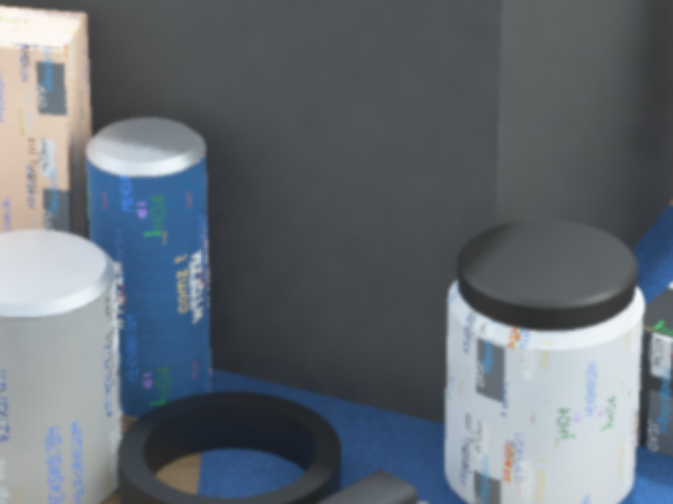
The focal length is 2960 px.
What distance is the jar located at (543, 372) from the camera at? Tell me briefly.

1.24 m from the camera.

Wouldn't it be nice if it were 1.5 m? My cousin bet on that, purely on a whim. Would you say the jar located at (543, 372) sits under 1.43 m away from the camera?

Yes

